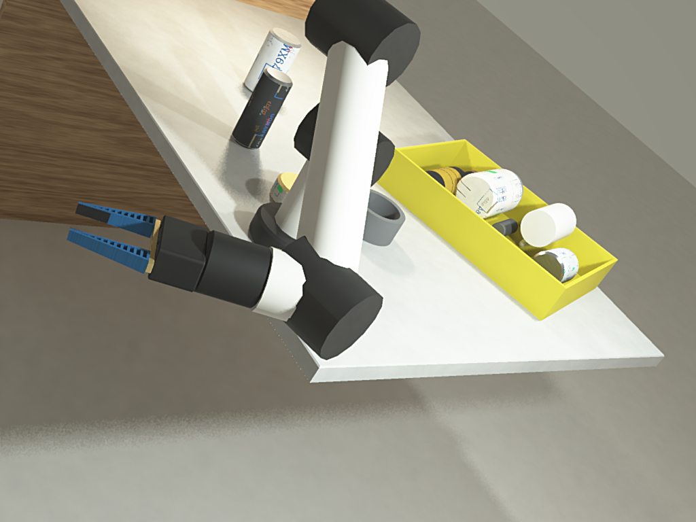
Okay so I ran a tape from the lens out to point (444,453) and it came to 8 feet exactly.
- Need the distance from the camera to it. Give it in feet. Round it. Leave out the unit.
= 8
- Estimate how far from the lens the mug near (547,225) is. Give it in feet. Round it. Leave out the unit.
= 6
